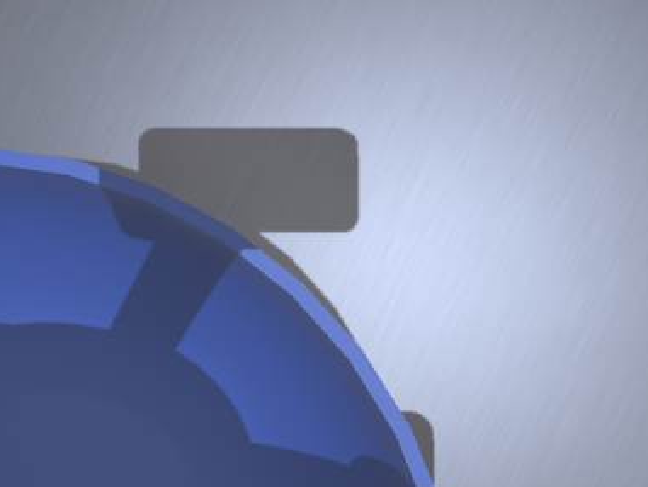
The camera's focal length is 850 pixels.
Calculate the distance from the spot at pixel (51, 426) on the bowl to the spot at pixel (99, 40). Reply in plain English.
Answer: About 99 mm apart.
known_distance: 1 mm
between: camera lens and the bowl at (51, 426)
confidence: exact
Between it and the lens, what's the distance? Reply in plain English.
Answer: That 1 mm doesn't fit this picture. I'd estimate 216 mm.
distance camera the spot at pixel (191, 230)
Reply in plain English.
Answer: It's about 164 mm away.
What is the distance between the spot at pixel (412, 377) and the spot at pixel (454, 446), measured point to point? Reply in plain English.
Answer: Estimated: 21 mm.
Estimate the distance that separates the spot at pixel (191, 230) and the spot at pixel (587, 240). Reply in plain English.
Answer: Around 106 mm, point to point.
